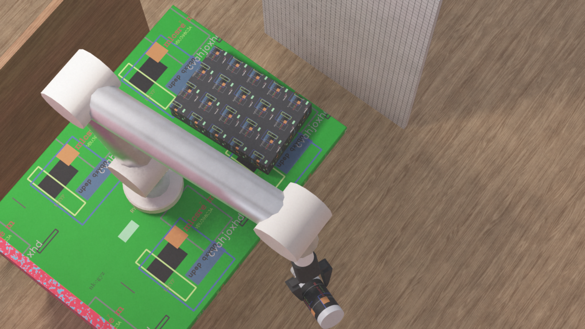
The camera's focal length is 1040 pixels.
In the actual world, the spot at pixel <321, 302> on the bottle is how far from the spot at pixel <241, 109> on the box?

Straight line: 0.53 meters.

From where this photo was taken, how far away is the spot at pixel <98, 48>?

Depth: 2.8 meters.

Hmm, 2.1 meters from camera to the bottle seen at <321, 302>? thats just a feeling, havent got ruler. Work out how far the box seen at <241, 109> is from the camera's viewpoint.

Maybe 2.49 meters.

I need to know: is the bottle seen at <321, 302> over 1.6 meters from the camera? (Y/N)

Y

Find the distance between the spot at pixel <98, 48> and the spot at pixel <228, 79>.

Straight line: 0.48 meters.

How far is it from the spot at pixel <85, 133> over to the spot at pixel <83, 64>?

Close to 0.52 meters.

